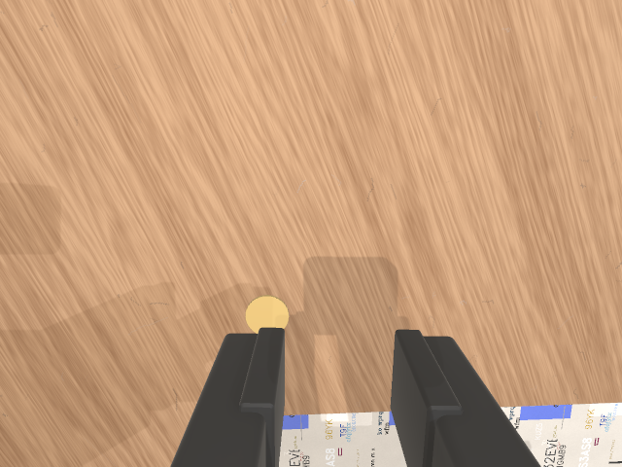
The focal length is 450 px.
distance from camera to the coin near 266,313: 0.235 meters
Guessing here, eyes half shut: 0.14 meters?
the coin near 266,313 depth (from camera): 0.235 meters
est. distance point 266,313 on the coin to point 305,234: 0.047 meters
